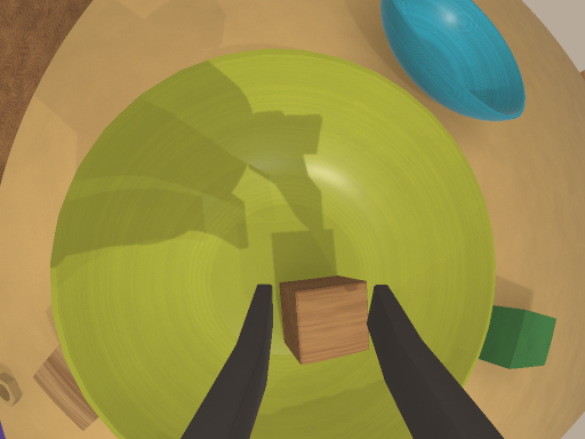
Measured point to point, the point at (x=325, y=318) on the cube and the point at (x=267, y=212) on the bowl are 0.061 m apart.
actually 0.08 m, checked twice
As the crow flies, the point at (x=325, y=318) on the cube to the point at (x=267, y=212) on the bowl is 0.08 m.
